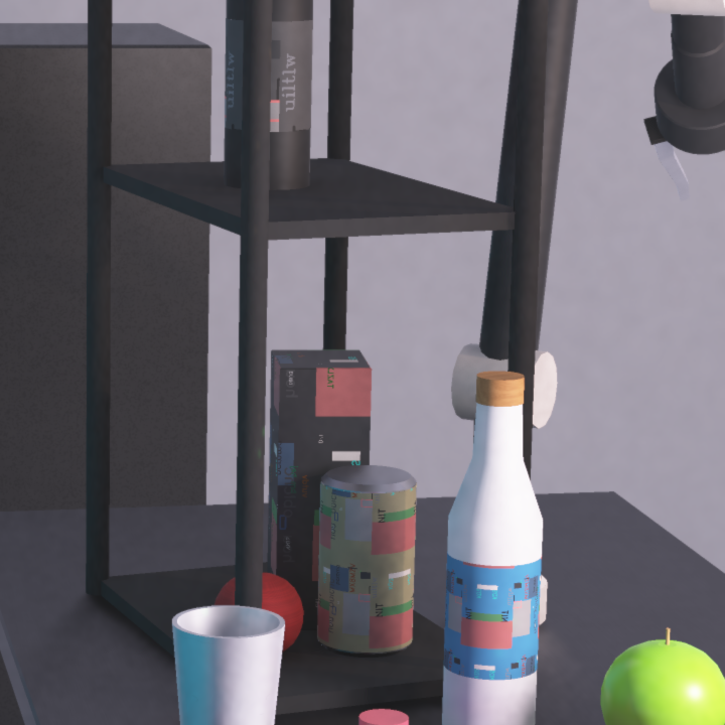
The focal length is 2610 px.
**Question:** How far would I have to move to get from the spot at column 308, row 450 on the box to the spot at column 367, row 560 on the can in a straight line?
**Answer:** Roughly 0.3 feet.

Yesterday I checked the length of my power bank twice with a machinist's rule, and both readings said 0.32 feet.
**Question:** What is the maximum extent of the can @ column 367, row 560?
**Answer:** Roughly 0.4 feet.

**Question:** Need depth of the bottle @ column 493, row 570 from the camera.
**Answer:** I'd say 5.4 feet.

